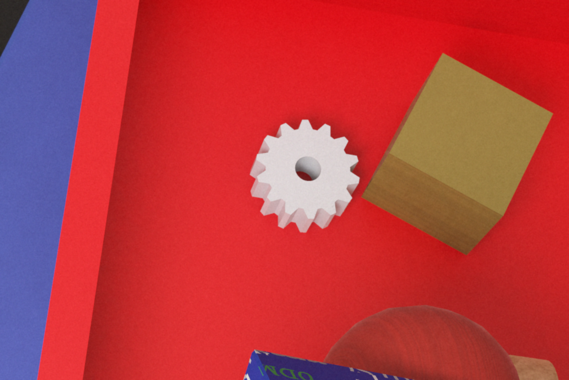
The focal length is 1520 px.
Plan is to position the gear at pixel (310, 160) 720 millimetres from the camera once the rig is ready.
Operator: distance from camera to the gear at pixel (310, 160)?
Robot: around 546 millimetres
